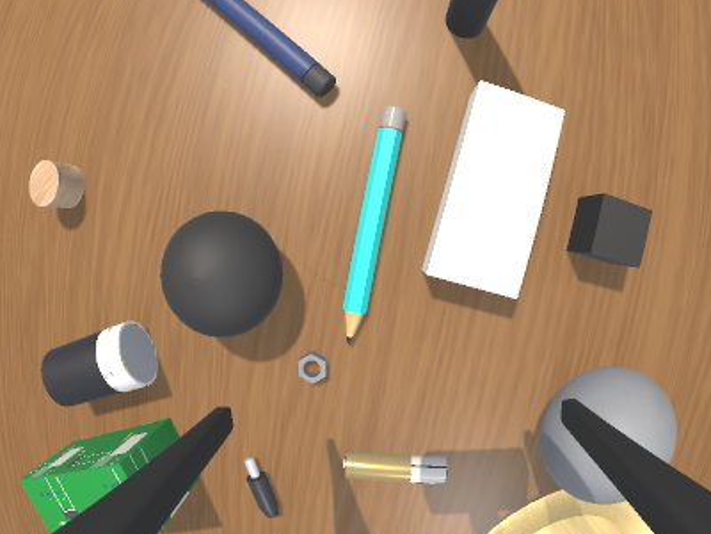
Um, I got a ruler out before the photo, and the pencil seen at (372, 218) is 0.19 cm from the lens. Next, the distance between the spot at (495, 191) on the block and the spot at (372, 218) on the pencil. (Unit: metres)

0.055 m

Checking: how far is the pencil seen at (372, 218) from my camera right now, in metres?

I think there's been a mix-up: it looks like 0.192 m, not 0.19 cm.

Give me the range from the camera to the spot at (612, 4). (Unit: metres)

0.183 m

